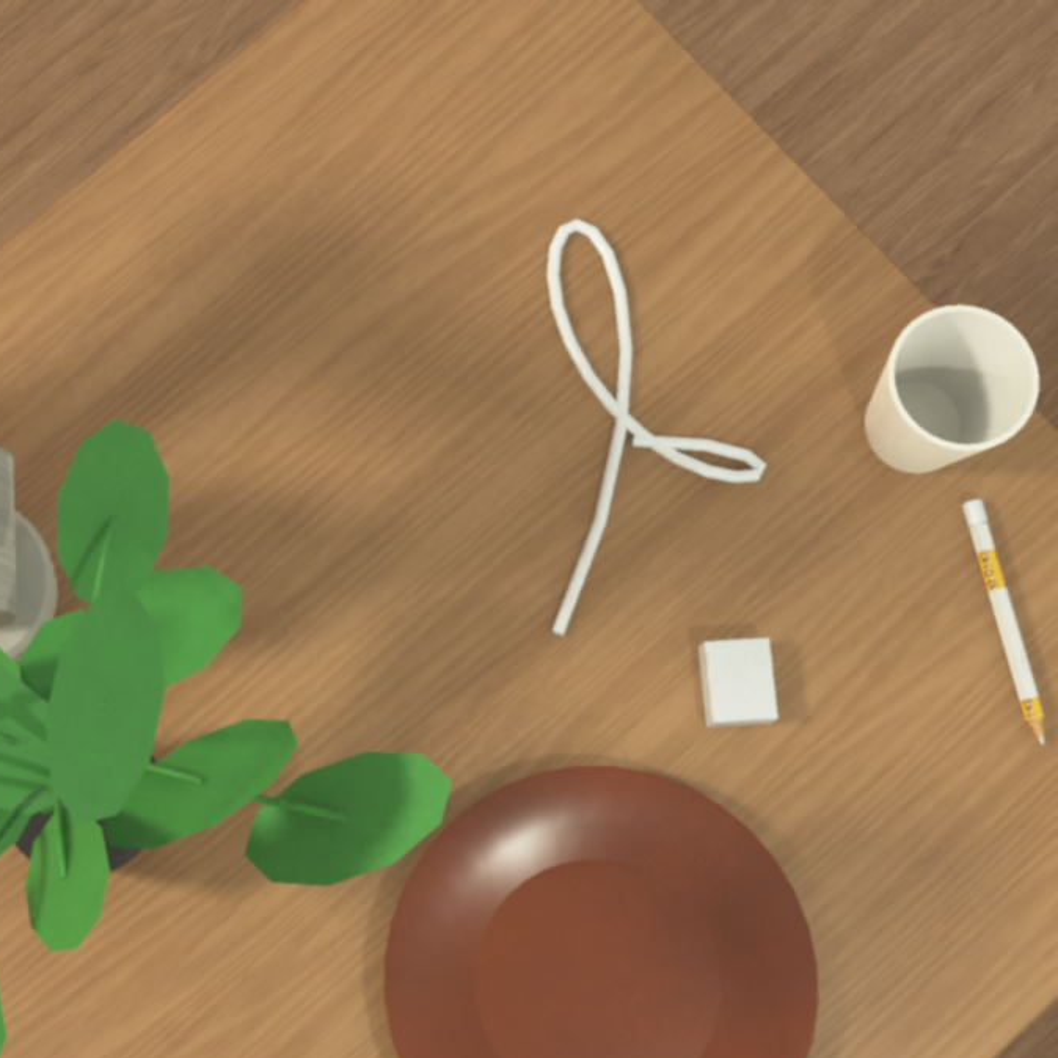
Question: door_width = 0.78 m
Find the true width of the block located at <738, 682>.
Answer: 0.04 m

